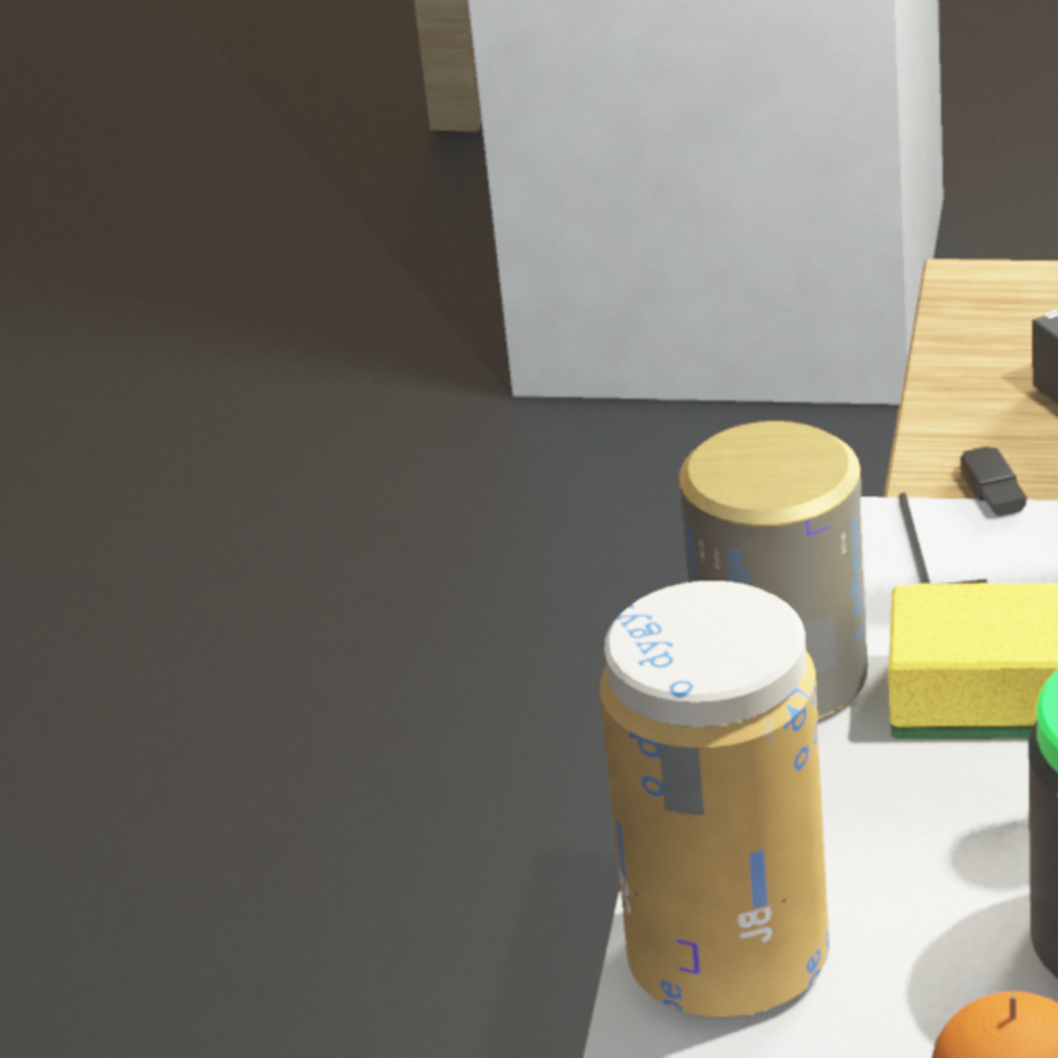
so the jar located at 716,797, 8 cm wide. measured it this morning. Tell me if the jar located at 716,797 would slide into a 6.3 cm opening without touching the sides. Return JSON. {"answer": false}
